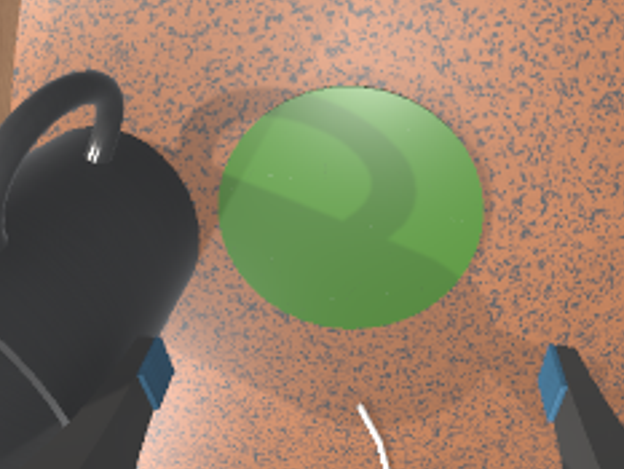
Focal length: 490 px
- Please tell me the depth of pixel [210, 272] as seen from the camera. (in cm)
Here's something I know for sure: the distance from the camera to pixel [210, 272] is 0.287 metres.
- 28.7 cm
